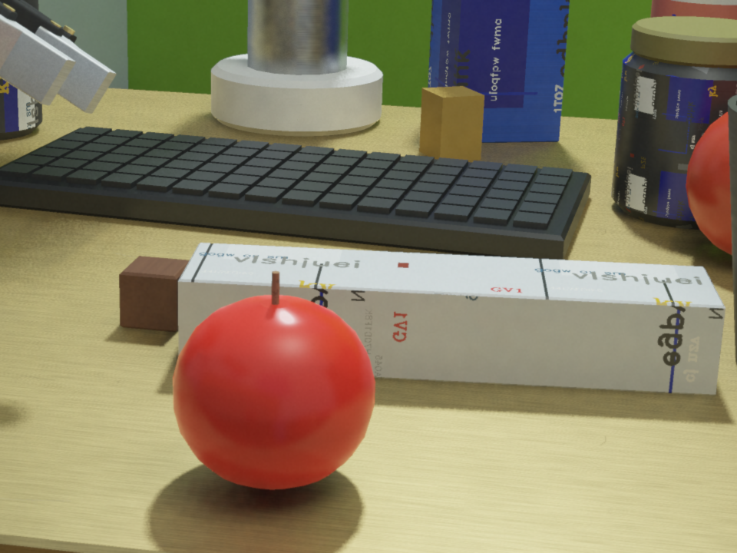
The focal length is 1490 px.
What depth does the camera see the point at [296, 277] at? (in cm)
55.6
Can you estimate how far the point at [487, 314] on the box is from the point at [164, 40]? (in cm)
434.1
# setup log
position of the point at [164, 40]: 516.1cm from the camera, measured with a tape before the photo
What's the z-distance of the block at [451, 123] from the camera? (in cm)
95.1
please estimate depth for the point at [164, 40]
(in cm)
516.1
